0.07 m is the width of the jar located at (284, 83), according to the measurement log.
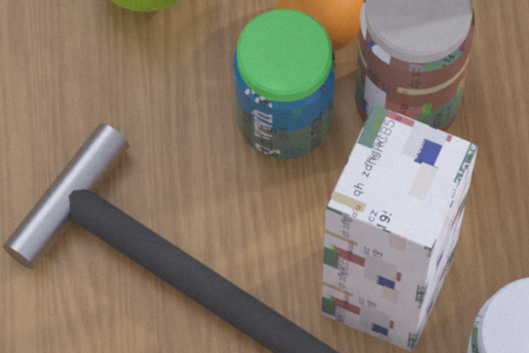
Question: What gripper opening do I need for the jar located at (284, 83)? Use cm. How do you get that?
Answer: True span = 7.0 cm (given)
No estimate is needed, so the answer is 7.0 cm.
